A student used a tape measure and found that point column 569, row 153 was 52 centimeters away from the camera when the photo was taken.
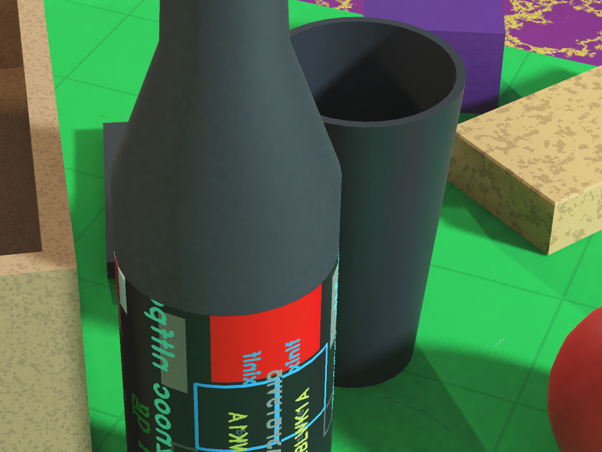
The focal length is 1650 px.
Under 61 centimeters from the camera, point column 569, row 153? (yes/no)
Yes.
